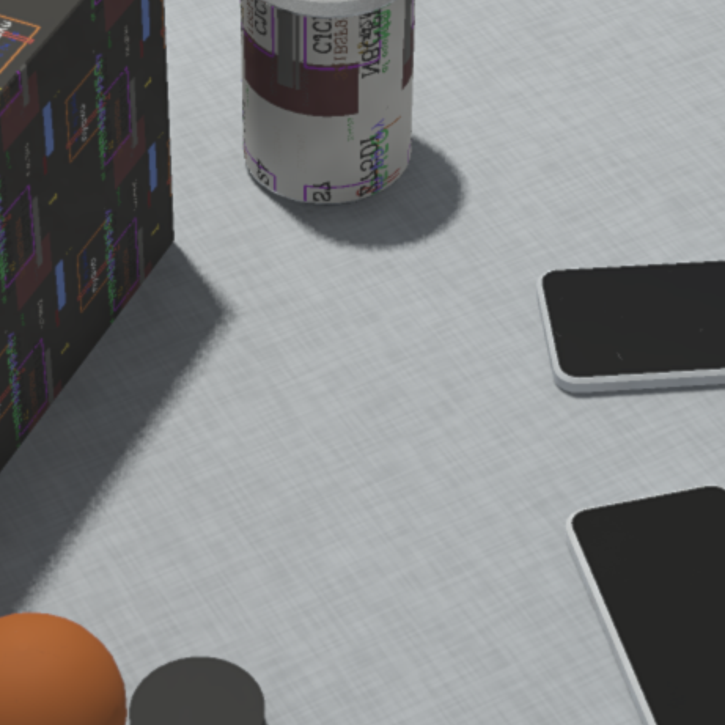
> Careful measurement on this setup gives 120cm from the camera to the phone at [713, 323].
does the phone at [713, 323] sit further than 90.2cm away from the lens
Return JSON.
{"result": true}
